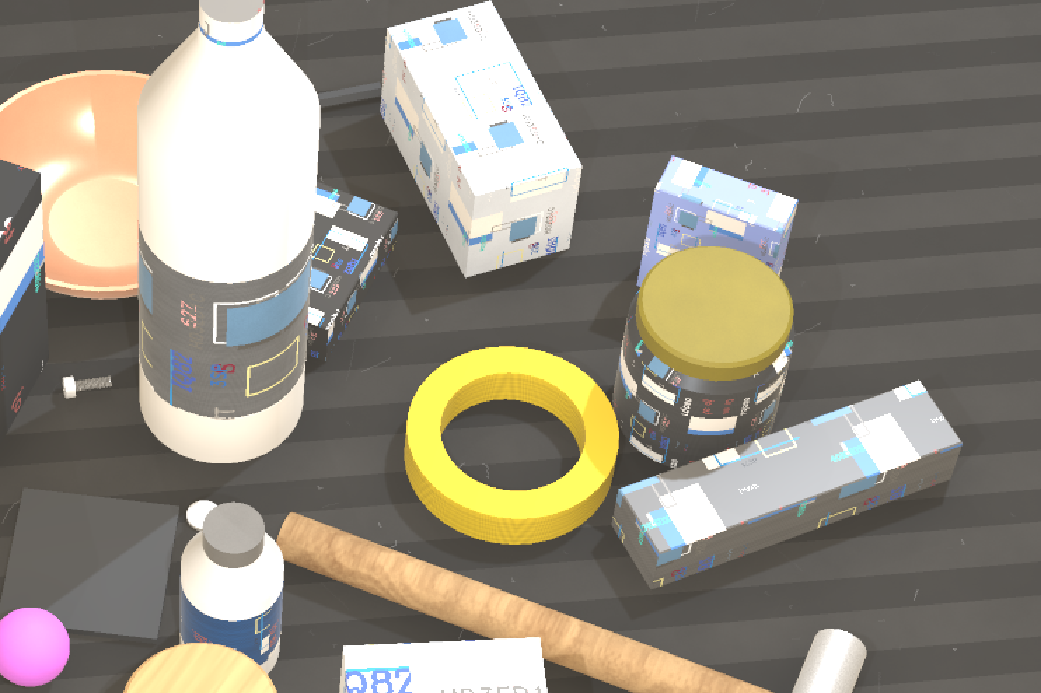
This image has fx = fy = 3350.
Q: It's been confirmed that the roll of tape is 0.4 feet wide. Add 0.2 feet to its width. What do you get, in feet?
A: 0.6 feet
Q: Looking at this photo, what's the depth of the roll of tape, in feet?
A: 6.3 feet
